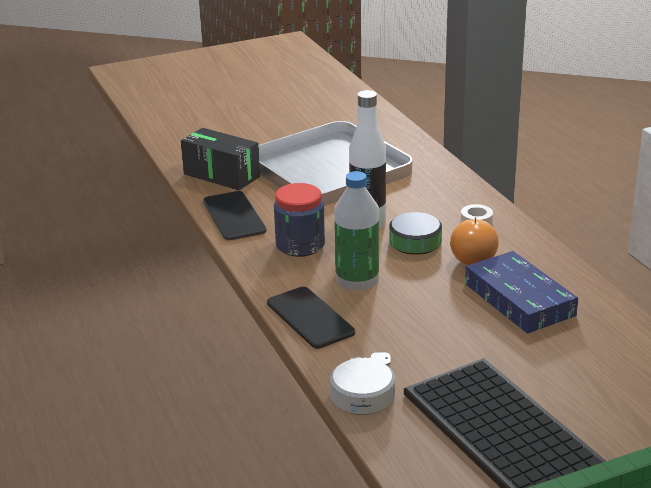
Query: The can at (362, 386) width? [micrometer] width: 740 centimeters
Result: 740 centimeters can't be right. It looks like about 8 centimeters.
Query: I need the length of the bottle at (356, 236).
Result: 18 centimeters
